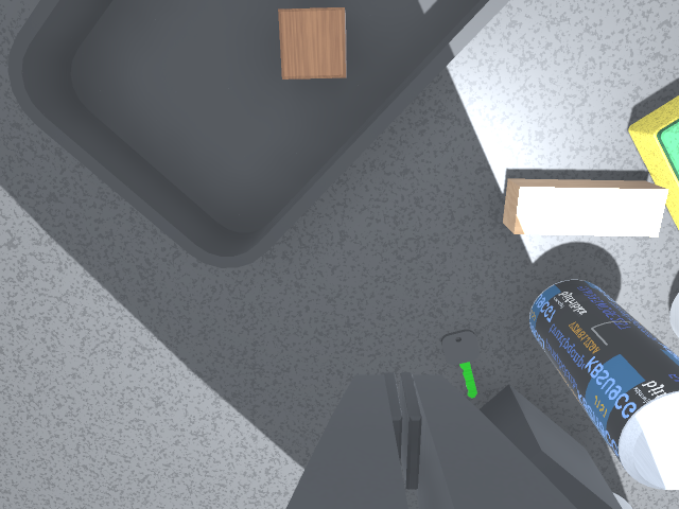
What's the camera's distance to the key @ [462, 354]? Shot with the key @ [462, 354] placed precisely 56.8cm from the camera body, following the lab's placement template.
The stated value is 56.8cm.
